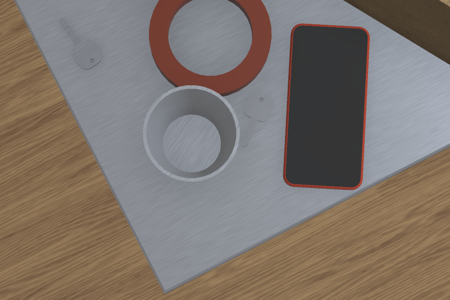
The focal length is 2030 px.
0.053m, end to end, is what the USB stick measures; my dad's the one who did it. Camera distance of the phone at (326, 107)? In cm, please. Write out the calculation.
Physical span: about 14.7 cm
Edges: (322, 188), (331, 25)
Span in the image = sqrt((331 - 322)^2 + (188 - 25)^2) = 163 px
Depth = focal length * physical span / span in the image = 2030 * 14.7 / 163 = 183.1 cm
